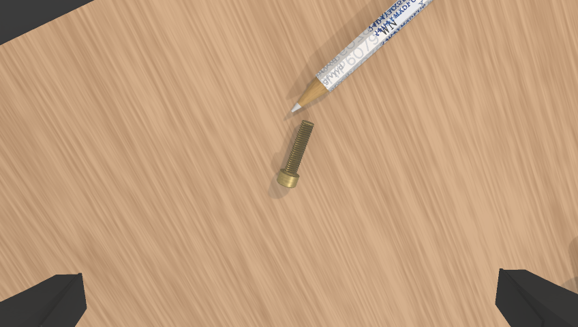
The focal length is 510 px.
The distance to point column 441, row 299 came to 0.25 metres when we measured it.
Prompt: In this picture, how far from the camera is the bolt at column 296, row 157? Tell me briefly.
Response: 0.218 metres from the camera.

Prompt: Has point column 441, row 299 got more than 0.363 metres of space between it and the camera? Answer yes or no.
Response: No

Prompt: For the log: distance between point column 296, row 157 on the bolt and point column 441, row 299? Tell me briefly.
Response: It comes to 0.105 metres.

